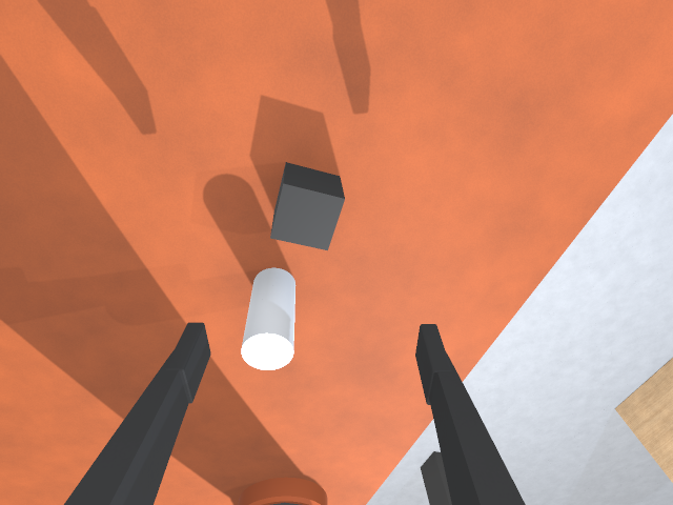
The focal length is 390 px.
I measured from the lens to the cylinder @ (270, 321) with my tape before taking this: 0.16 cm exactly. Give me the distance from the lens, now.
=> About 20.1 cm, going by the photo. Is 0.16 cm a typo?
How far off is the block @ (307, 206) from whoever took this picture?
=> 18.9 cm.
